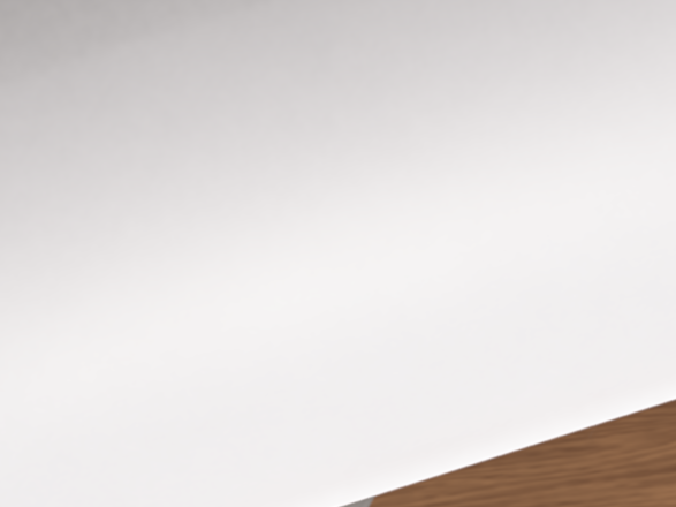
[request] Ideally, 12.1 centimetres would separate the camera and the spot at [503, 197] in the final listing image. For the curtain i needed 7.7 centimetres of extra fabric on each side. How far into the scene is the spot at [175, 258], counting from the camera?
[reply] 18.2 centimetres
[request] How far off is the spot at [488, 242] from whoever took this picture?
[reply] 18.8 centimetres
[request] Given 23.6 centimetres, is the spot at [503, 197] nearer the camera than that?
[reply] yes
